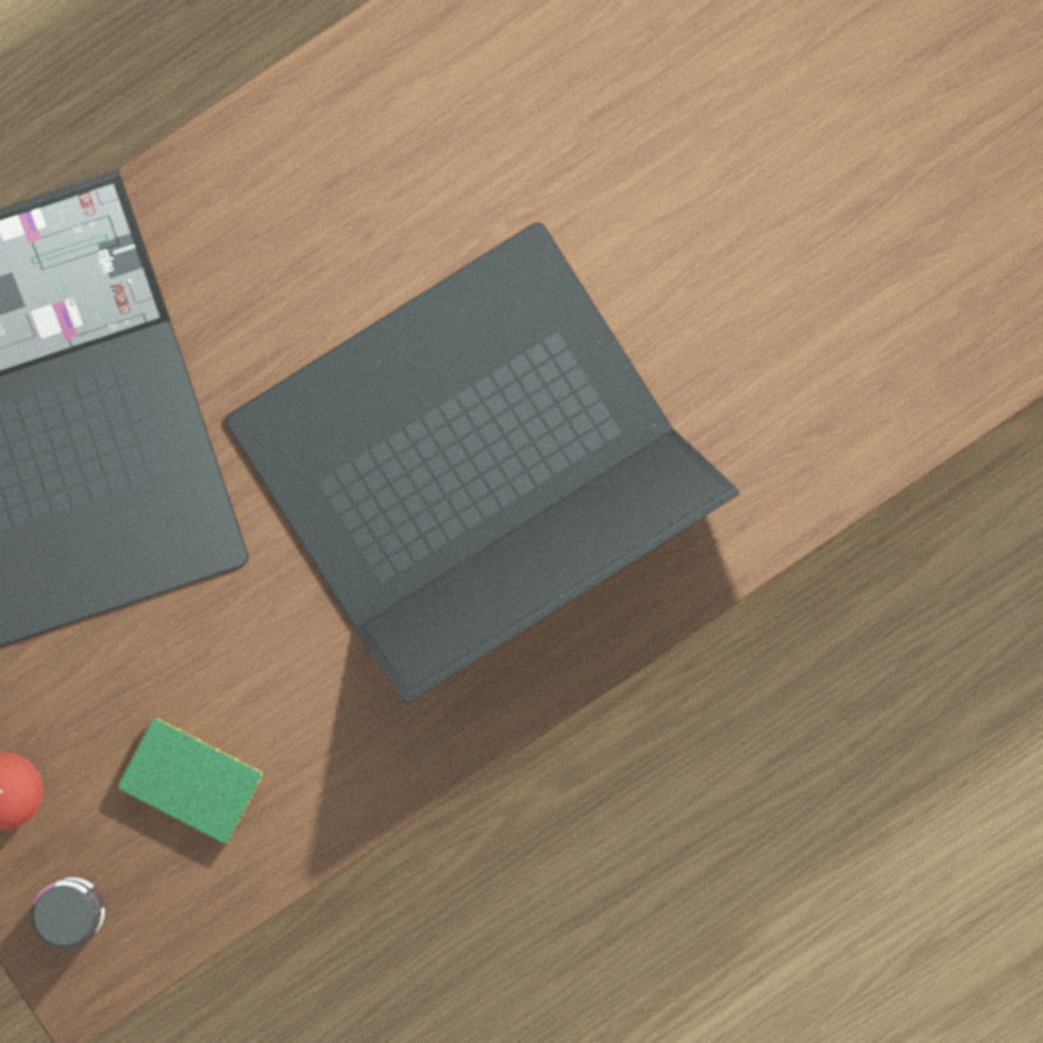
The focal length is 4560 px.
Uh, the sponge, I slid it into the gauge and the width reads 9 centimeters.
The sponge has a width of 9 centimeters.
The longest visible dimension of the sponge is 14 centimeters.
